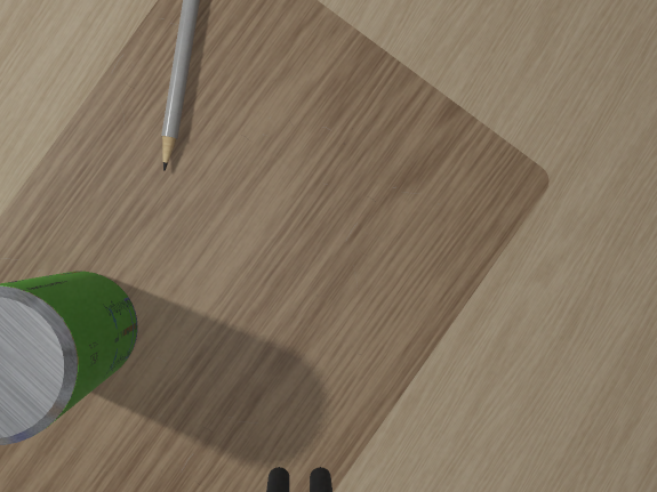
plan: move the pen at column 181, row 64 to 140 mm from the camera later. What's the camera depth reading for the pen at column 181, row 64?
379 mm

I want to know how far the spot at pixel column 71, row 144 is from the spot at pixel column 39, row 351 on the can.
160 mm

